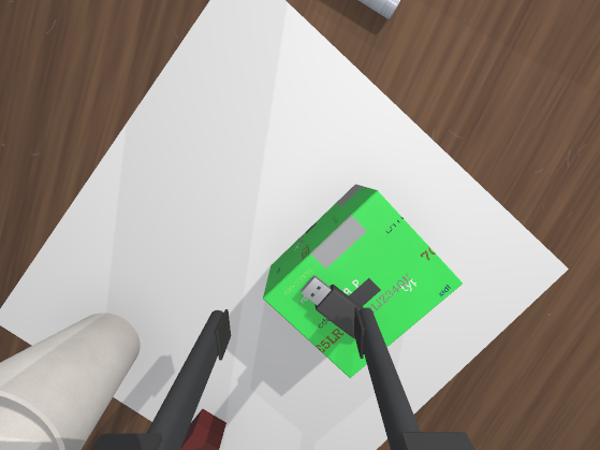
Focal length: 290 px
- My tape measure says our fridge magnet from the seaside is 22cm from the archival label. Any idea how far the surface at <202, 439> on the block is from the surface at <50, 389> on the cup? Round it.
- 12cm.
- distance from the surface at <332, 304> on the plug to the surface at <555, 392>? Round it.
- 25cm.
